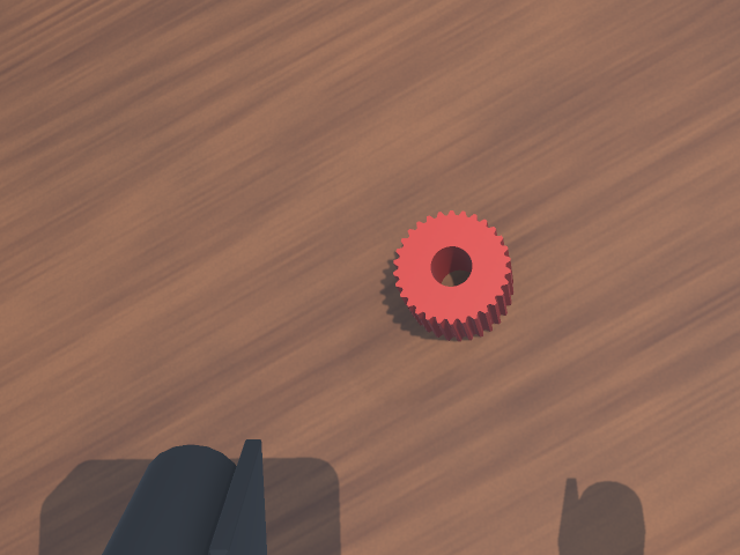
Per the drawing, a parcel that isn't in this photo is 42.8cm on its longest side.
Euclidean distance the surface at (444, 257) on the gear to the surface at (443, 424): 3.9cm.
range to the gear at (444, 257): 21.2cm.
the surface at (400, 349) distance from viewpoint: 22.2cm.
